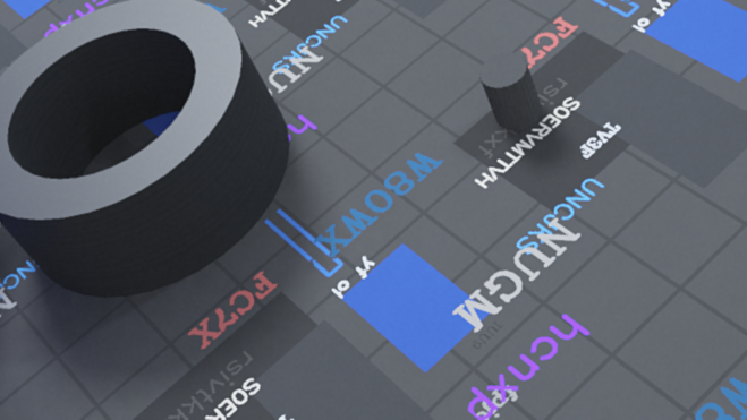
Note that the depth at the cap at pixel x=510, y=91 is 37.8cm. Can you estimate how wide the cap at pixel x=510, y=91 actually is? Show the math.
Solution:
Depth = 37.8 cm (as stated)
Edges: (489, 99), (533, 82)
Apparent span = sqrt((533 - 489)^2 + (99 - 82)^2) = 47 px
Focal length: about 1300 px
Real span = depth * apparent span / focal length = 37.8 * 47 / 1300 = 1.4 cm
